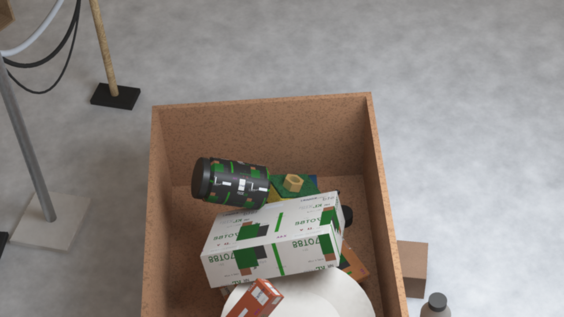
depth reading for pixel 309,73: 2.1 meters
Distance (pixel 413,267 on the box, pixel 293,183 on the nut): 0.26 meters
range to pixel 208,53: 2.15 meters
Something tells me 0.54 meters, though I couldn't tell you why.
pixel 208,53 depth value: 2.15 meters
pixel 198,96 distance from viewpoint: 2.06 meters
